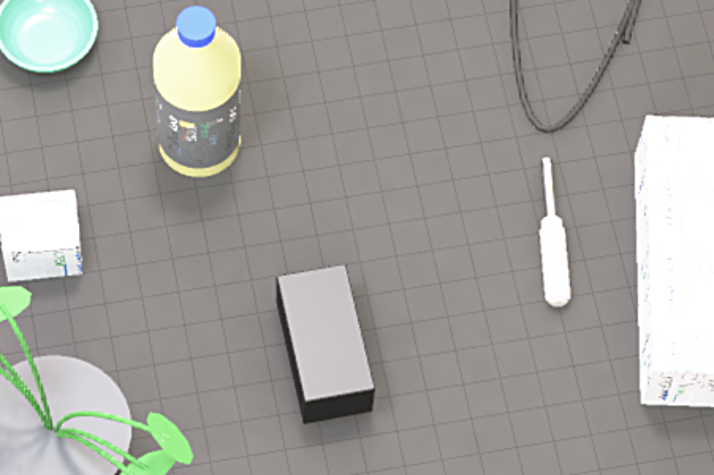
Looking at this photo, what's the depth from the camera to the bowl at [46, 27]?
225 cm
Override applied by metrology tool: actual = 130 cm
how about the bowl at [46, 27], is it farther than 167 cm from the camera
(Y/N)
N
